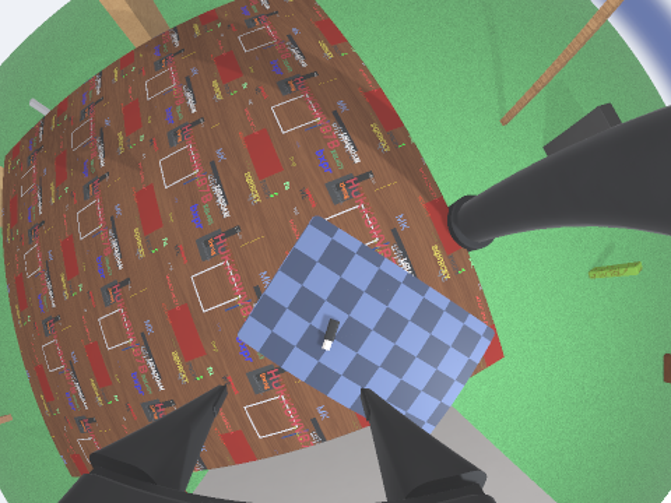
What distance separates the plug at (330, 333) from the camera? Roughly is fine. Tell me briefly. Close to 43 cm.
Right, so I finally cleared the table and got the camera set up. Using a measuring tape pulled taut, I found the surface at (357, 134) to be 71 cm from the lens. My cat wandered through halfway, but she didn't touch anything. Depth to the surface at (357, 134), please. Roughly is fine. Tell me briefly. 71 cm.
